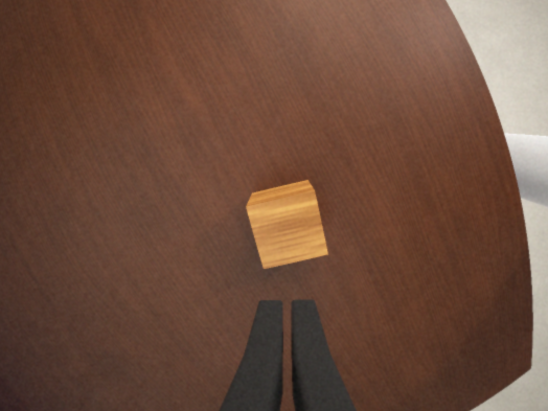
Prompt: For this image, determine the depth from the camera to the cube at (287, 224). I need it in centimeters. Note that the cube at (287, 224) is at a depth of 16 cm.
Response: 16 cm

